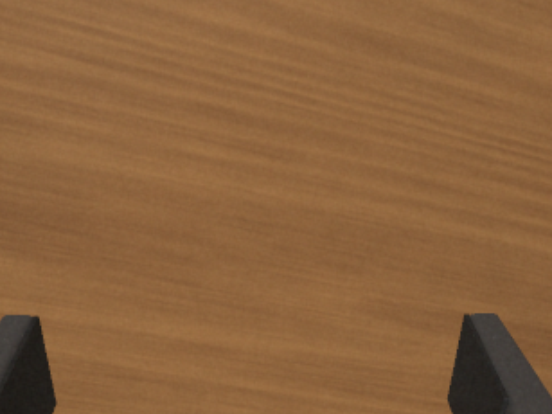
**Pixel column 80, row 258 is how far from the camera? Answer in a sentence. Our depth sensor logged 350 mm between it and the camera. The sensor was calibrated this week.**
It's 350 mm away.

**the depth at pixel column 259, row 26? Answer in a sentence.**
The camera is 300 mm from pixel column 259, row 26.

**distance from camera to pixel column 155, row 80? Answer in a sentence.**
It's 308 mm away.

